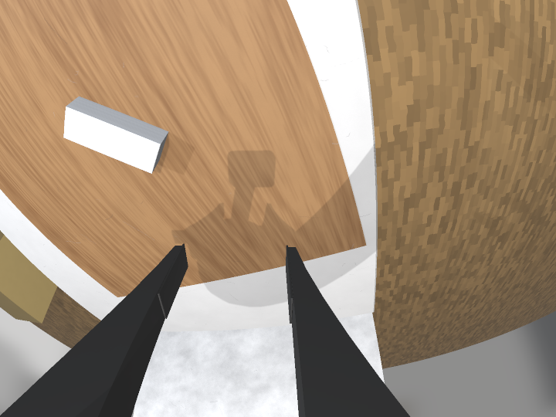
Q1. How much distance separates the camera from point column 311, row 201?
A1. Somewhere near 10 inches.

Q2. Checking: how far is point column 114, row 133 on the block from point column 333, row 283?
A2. About 11.7 inches.

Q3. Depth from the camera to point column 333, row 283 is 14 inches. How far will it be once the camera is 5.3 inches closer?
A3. Going by the figure you gave, it's 8.7 inches.

